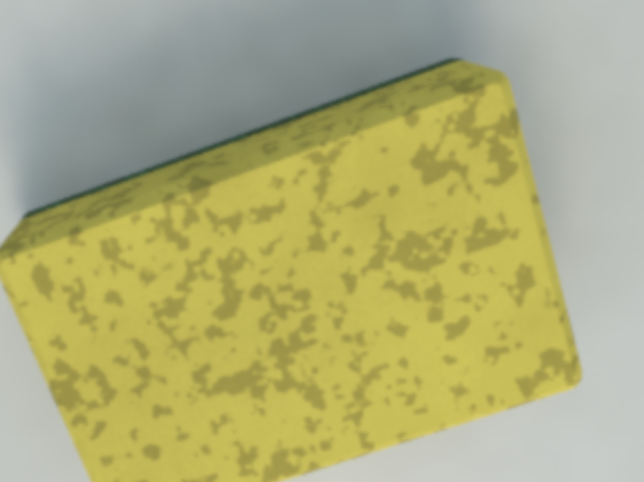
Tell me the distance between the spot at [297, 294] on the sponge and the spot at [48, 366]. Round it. around 5 centimetres
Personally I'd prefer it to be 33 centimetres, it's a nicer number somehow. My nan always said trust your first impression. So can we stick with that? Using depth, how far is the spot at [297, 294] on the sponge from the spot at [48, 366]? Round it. around 5 centimetres
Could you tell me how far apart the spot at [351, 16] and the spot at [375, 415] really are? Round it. around 8 centimetres
